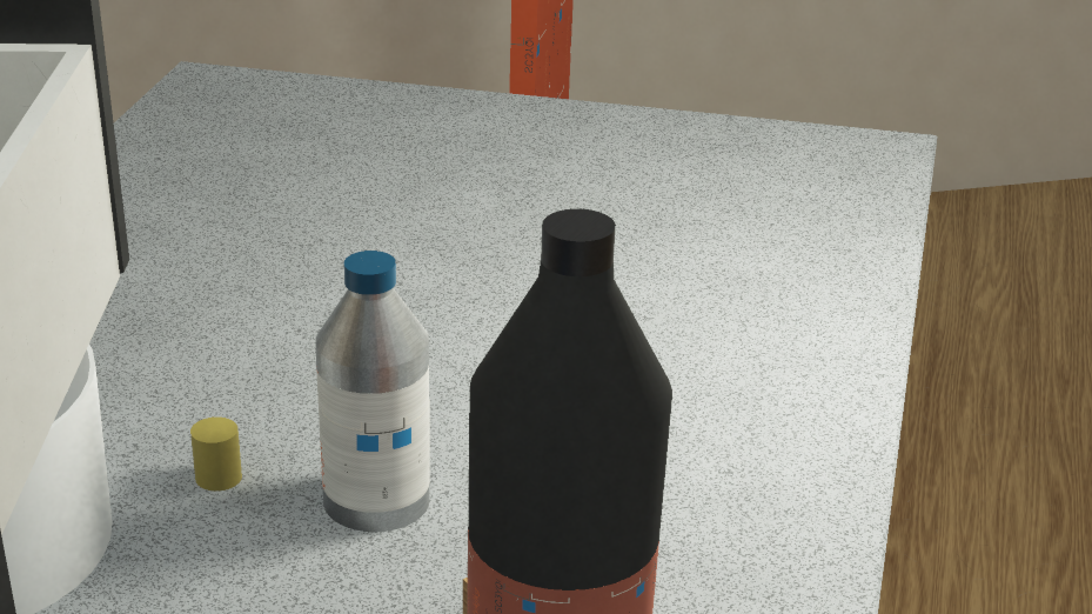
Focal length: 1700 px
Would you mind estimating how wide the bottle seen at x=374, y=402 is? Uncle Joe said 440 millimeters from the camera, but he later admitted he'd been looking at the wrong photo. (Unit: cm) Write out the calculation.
Distance ≈ 101.0 cm
Edge pixels: (318, 391), (428, 390)
Size in pixels = √((428 - 318)² + (391 - 390)²) = 110 px
True size = distance × size in pixels / focal length = 101.0 × 110 / 1700 = 6.5 cm
